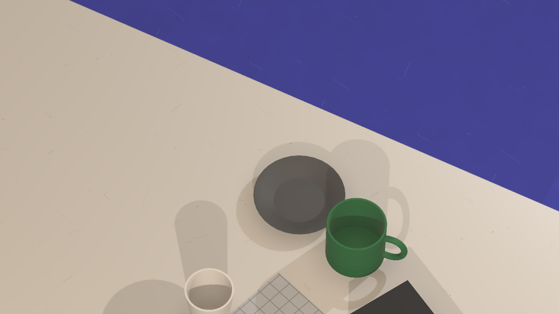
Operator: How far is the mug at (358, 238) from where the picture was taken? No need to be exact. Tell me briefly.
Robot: Looks like 3.8 m.
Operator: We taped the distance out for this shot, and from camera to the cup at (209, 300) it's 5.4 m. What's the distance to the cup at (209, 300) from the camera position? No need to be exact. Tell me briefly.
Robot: The answer is 5.4 m.
